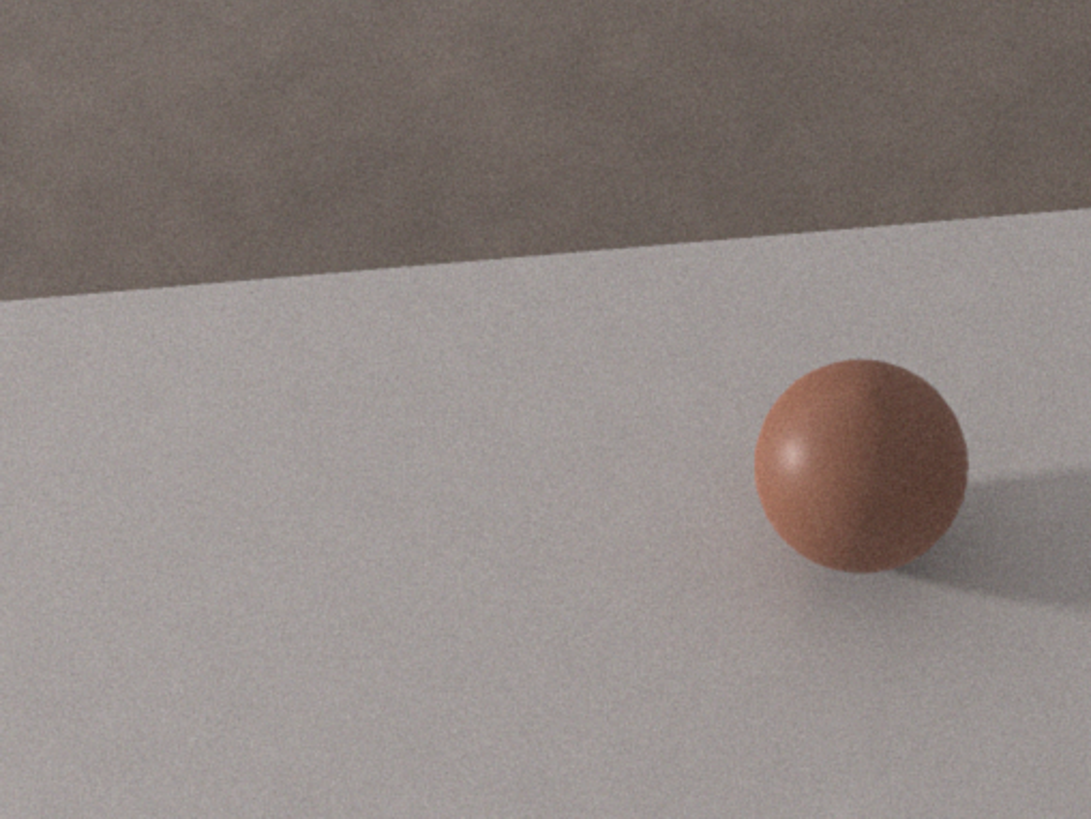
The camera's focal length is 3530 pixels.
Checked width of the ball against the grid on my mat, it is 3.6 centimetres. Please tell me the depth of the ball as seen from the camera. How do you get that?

True size ≈ 3.6 cm (your figure)
Endpoints: (755, 465), (967, 465)
Size in the image = 967 − 755 = 212 px
Depth = focal length × true size / size in the image = 3530 × 3.6 / 212 = 59.9 cm
